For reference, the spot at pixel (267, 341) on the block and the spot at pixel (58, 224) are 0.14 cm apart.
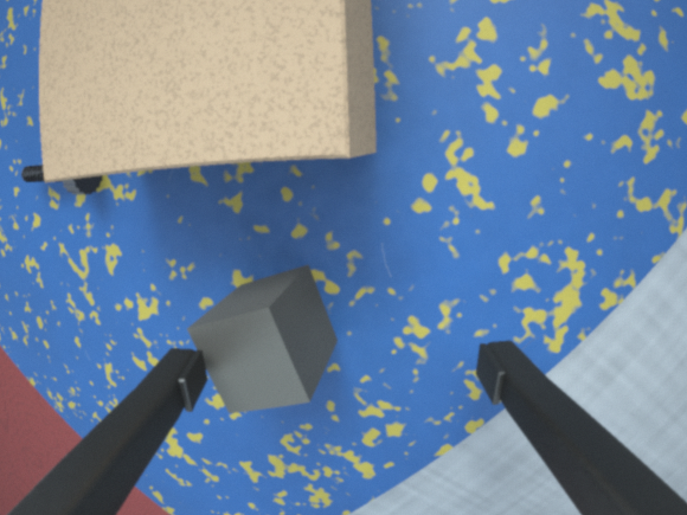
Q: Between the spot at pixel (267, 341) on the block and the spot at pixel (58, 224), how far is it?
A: Roughly 0.135 m. The 0.14 cm figure must have the wrong number or unit.
